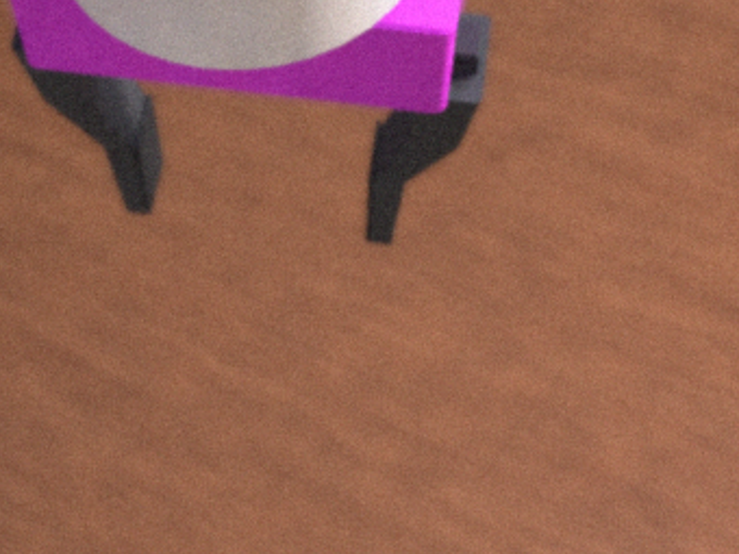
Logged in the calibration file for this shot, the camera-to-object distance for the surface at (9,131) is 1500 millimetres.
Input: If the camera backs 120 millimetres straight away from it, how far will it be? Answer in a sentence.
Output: It works out to 1620 millimetres.
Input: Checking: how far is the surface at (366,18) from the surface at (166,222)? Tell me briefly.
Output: Straight line: 1237 millimetres.
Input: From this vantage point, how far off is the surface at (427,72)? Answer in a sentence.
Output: It's 200 millimetres away.
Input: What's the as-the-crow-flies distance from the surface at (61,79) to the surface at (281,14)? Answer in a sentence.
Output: I get 59 millimetres.
